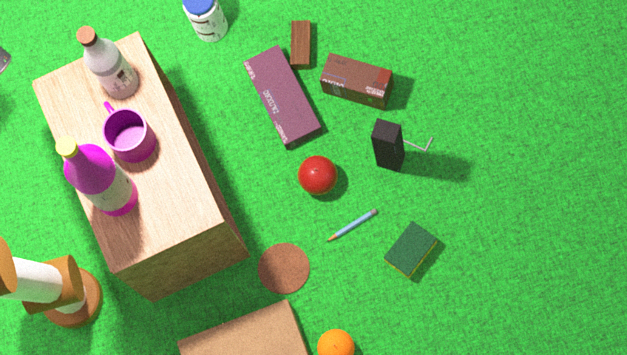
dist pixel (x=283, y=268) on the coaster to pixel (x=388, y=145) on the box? Around 0.33 meters, point to point.
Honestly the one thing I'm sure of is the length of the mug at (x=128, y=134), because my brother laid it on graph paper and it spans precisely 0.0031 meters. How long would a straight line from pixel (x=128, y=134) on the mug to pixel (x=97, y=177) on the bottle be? About 0.24 meters apart.
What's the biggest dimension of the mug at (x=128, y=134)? I think there's been a mix-up: it looks like 0.11 meters, not 0.0031 meters.
